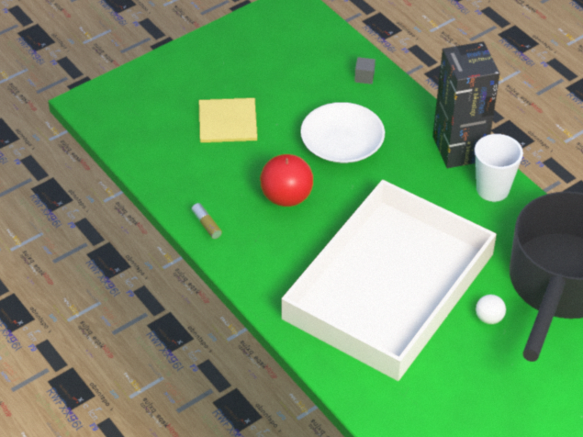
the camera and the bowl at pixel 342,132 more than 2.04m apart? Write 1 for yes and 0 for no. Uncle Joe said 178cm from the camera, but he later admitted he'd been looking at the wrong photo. 1
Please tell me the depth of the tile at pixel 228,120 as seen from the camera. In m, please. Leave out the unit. 2.47
